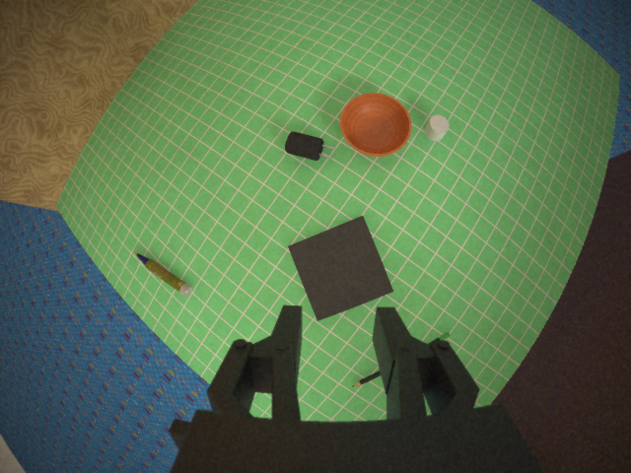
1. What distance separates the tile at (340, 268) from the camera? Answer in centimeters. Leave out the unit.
36
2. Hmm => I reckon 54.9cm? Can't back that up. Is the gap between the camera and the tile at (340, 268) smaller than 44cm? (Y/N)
Y
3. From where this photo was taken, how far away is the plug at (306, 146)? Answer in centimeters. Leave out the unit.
35.5
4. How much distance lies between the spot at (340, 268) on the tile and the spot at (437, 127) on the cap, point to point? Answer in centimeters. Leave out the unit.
22.1
